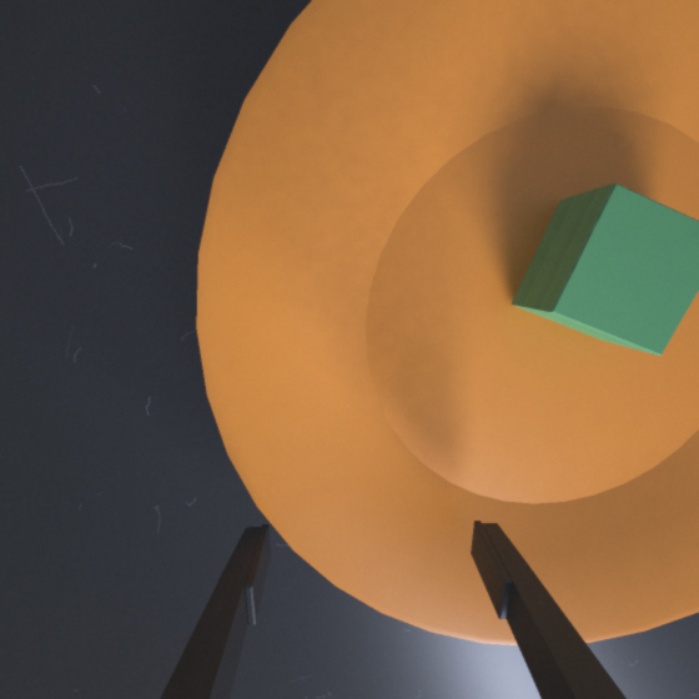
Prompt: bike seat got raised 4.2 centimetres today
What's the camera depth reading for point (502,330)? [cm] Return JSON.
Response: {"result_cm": 12.5}

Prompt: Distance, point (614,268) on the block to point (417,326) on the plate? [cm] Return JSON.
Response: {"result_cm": 5.8}

